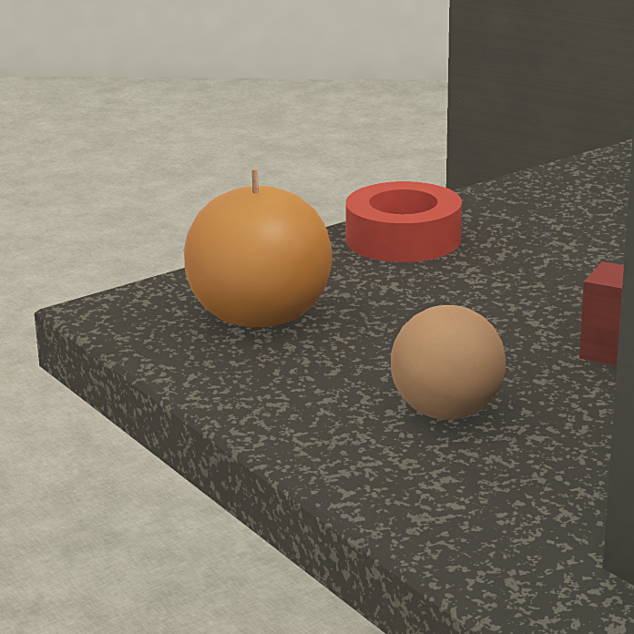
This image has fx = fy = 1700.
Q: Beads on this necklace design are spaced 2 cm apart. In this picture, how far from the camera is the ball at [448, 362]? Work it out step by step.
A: Physical size ≈ 4.2 cm
Opposite edges: (391, 362), (505, 362)
Size in the image = 505 − 391 = 114 px
Distance from the camera = focal length × physical size / size in the image = 1700 × 4.2 / 114 = 62.6 cm
